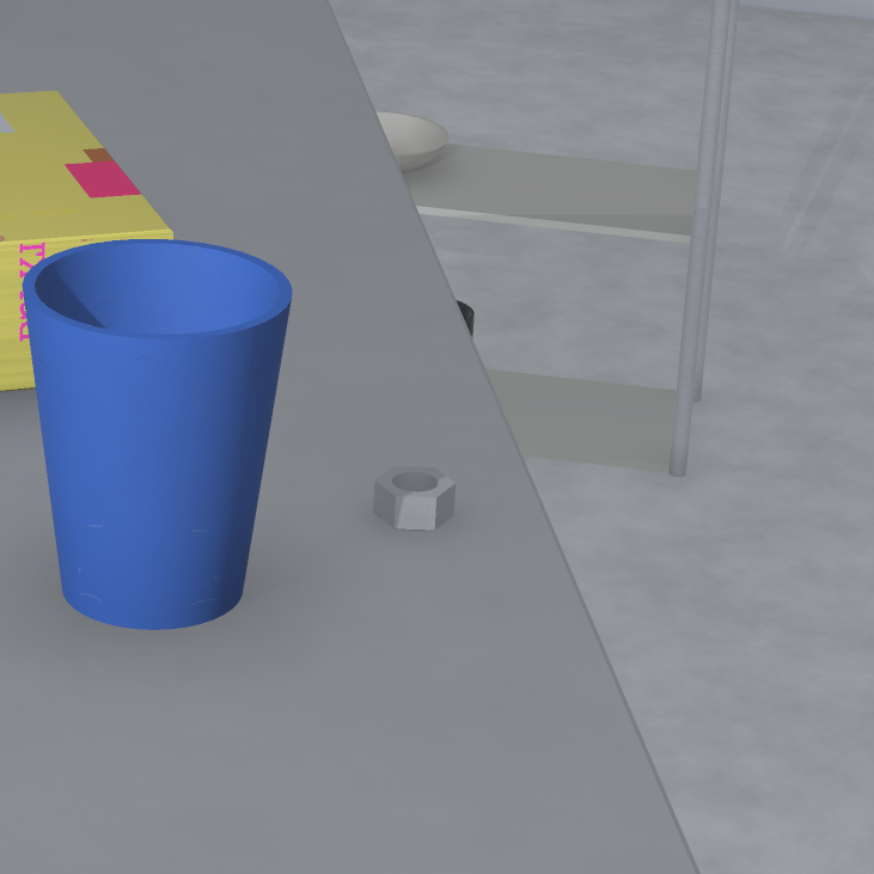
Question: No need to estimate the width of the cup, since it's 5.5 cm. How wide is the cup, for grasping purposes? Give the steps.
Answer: Actual span = 5.5 cm (as stated)
No estimate is needed, so the answer is 5.5 cm.
